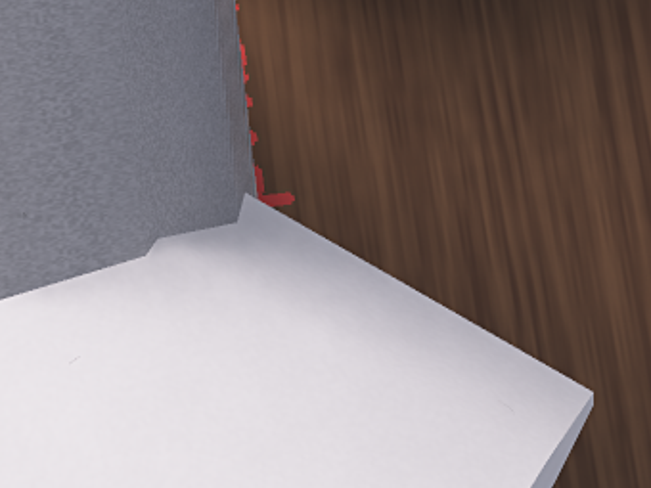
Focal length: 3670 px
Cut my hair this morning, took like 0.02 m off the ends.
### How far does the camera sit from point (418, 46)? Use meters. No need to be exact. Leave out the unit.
0.89

